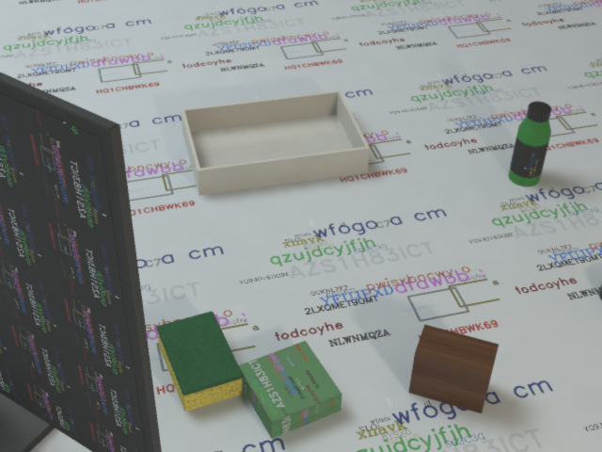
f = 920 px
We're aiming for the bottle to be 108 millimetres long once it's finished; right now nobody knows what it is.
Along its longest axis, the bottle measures 120 millimetres.
